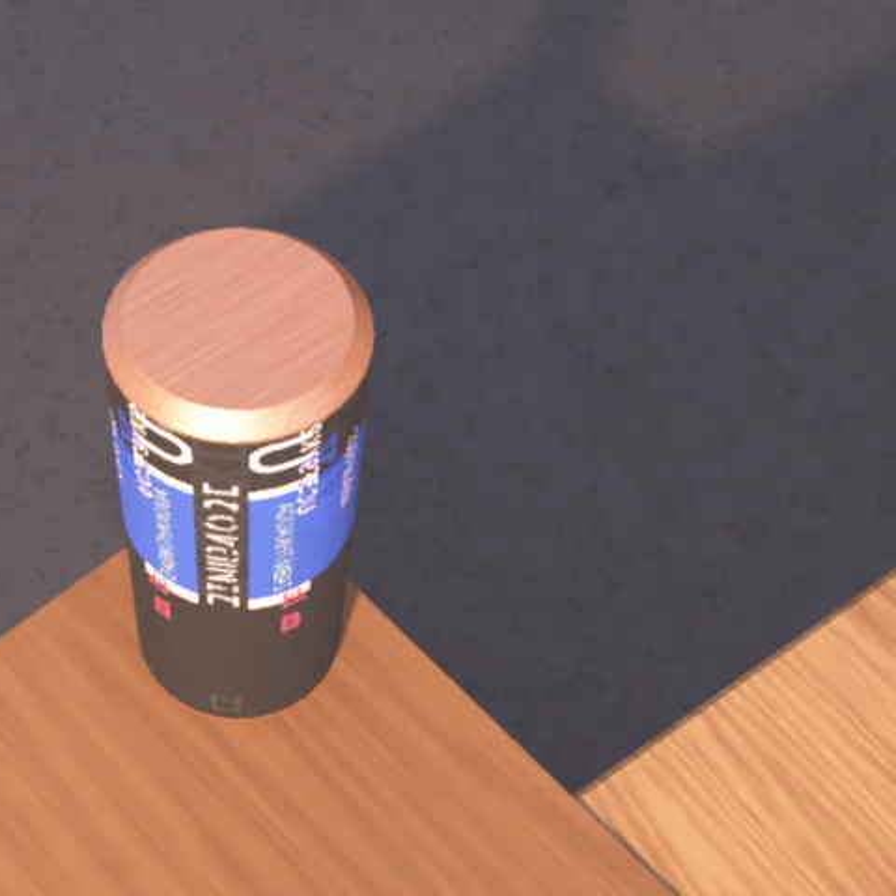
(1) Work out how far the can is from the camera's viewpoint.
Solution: approximately 295 millimetres
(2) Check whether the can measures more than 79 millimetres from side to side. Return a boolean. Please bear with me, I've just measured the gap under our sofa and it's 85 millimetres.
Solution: false
